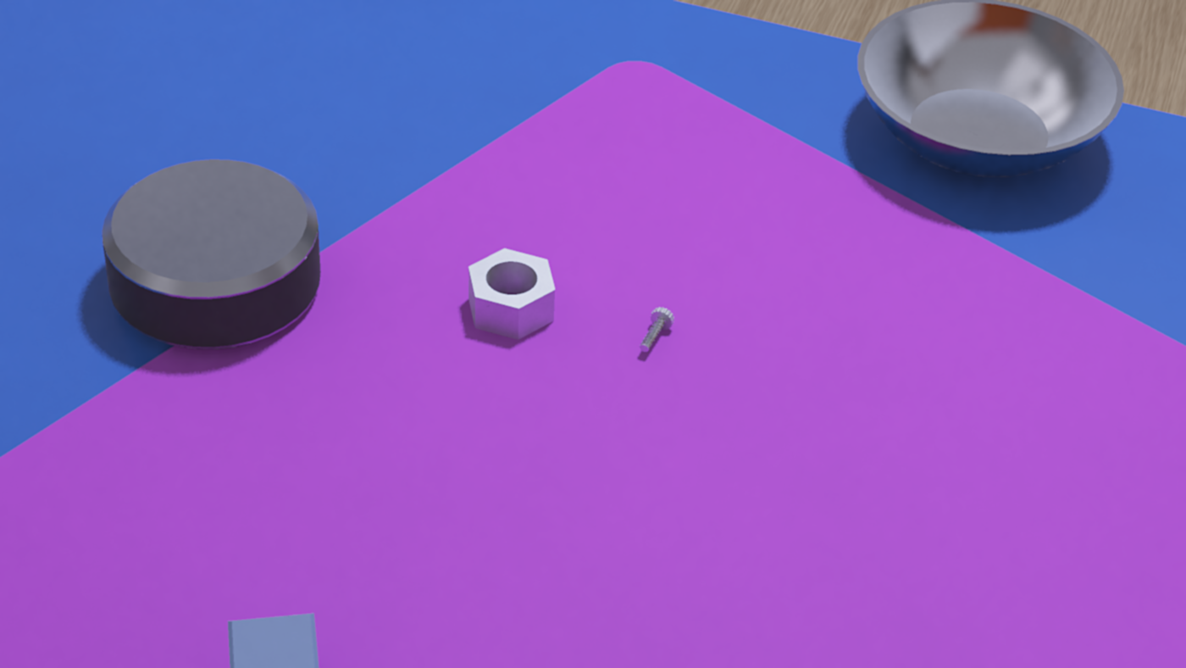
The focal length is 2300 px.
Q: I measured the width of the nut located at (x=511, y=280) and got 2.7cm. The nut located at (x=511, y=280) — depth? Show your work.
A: Real span ~ 2.7 cm (your figure)
Edge pixels: (468, 294), (554, 294)
Span in pixels = 554 - 468 = 86 px
Distance = focal length * real span / span in pixels = 2300 * 2.7 / 86 = 72.2 cm
